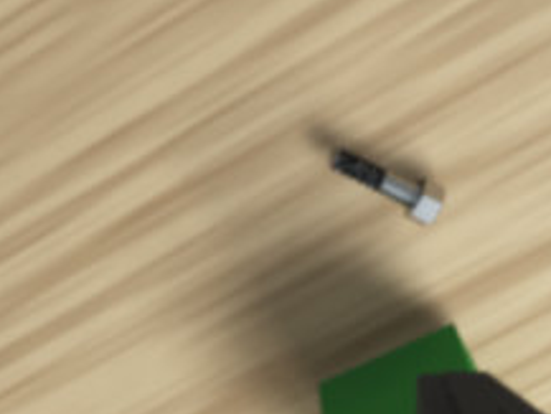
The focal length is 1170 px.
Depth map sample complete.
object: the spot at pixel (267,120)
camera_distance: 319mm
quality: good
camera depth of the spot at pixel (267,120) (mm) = 319
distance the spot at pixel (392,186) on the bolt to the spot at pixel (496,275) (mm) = 45
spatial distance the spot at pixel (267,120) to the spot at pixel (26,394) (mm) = 112
